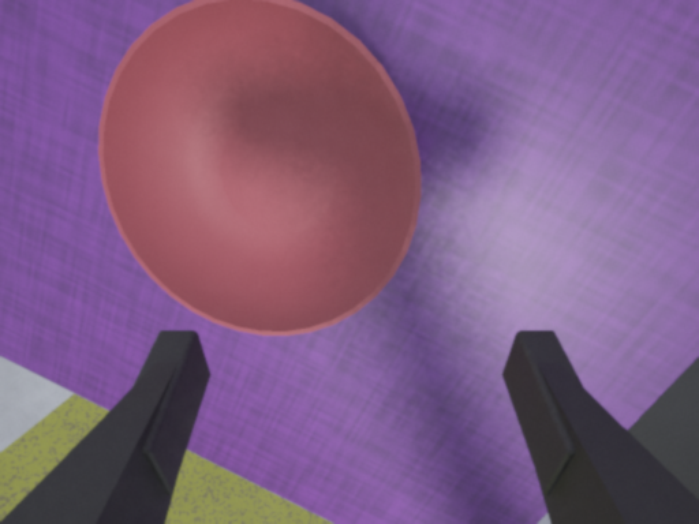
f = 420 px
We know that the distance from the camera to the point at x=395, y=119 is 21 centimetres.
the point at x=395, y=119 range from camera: 21 centimetres
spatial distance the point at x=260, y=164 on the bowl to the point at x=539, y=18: 17.3 centimetres
